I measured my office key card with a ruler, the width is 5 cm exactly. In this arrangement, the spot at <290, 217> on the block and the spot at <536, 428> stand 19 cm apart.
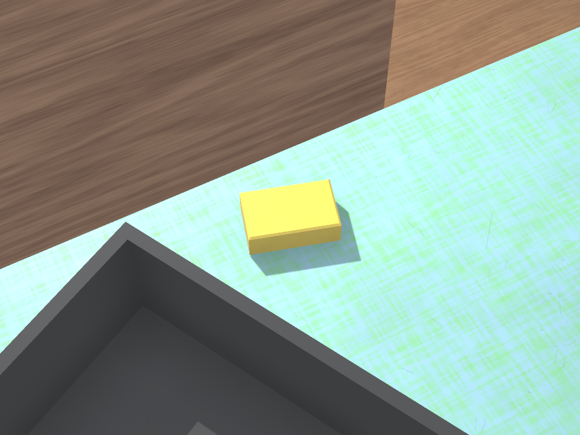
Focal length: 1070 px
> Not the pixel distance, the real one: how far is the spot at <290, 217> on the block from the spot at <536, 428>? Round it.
19 cm
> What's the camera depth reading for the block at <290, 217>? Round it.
65 cm
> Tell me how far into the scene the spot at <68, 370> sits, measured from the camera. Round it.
59 cm
